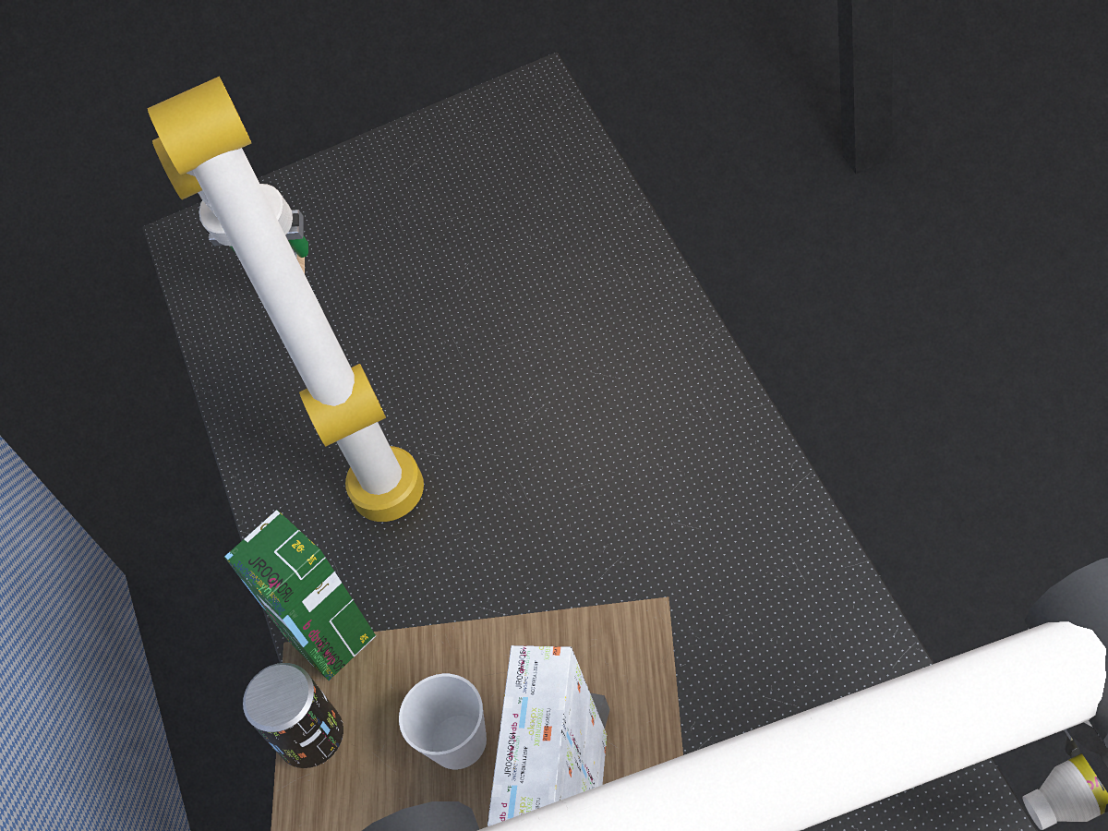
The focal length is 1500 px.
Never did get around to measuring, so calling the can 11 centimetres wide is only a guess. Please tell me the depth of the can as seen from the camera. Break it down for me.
Physical span ≈ 7.1 cm
Edge pixels: (266, 740), (321, 691)
Apparent span = sqrt((321 - 266)^2 + (740 - 691)^2) = 74 px
Distance = focal length * physical span / apparent span = 1500 * 7.1 / 74 = 143.9 cm
